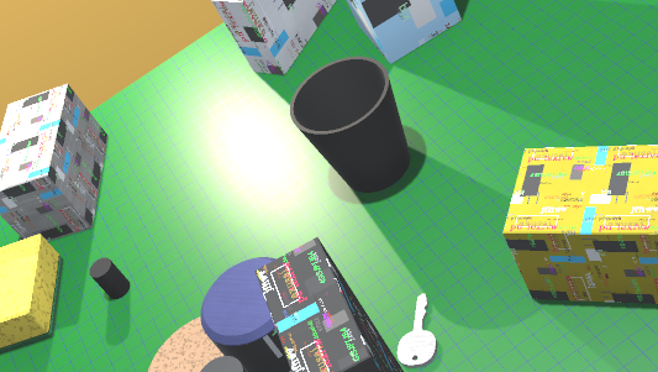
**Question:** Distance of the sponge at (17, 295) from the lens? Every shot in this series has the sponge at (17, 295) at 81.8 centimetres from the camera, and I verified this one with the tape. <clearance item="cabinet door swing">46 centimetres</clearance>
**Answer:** 81.8 centimetres

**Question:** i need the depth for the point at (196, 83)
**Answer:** 96.5 centimetres

